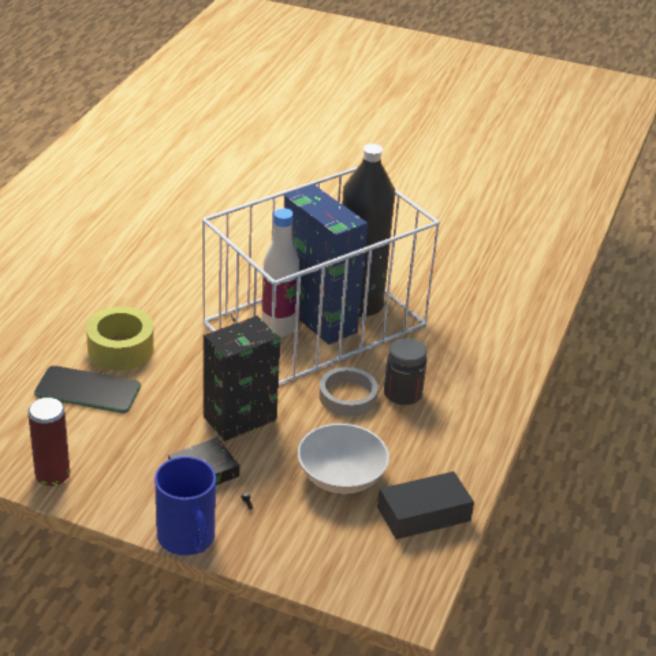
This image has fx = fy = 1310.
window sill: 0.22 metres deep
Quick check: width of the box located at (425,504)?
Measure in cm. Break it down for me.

Distance ≈ 189.3 cm
Edges: (419, 478), (431, 529)
Apparent size = √((431 − 419)² + (529 − 478)²) = 52 px
Real size = distance × apparent size ÷ focal length = 189.3 × 52 ÷ 1310 = 7.5 cm
